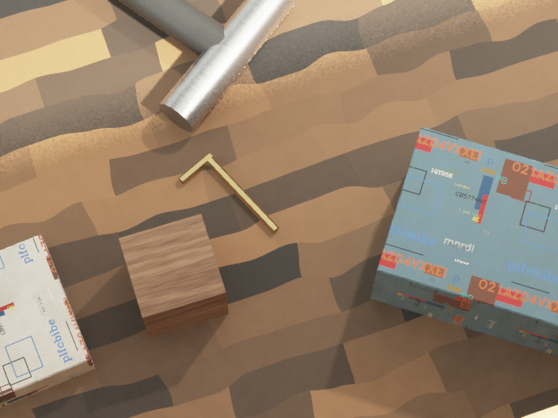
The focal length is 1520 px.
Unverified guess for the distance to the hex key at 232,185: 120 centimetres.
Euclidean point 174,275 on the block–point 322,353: 10.6 centimetres.
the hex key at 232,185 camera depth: 94.2 centimetres.
